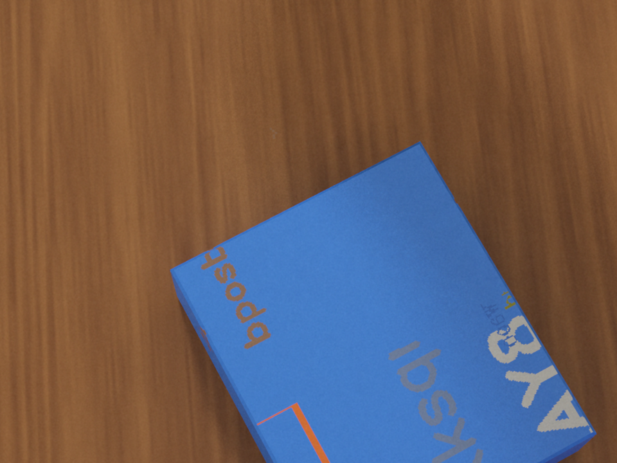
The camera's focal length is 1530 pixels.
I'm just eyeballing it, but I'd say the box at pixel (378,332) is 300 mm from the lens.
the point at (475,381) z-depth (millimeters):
383
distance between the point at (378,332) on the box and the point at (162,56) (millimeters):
109
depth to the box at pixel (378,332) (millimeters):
386
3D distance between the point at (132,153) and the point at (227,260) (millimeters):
56
